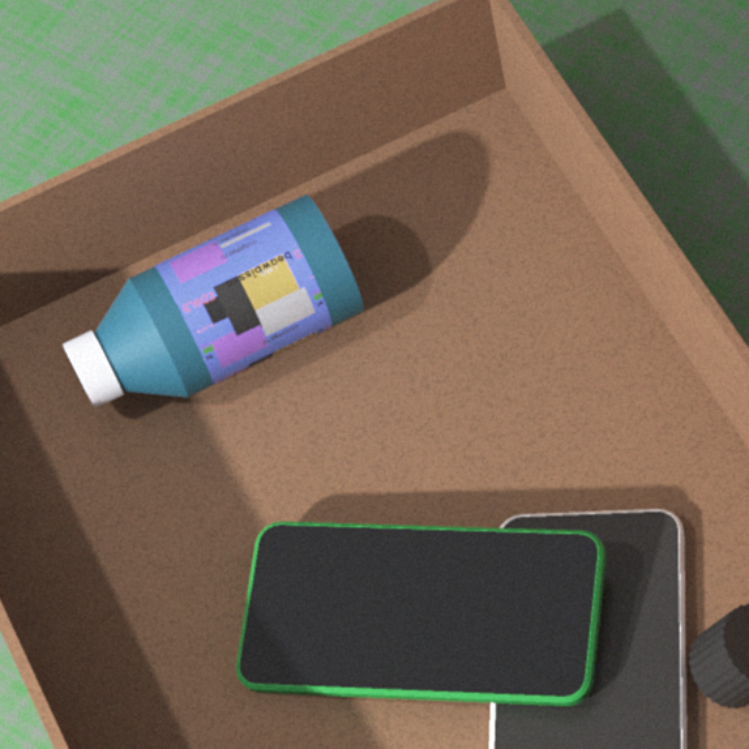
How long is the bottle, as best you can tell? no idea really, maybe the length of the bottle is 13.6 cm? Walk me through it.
Depth ≈ 107.0 cm
Opposite edges: (78, 376), (340, 249)
Size in pixels = √((340 - 78)² + (376 - 249)²) = 291 px
Focal length ≈ 2590 px
Physical size = depth · size in pixels / focal length = 107.0 · 291 / 2590 = 12.0 cm
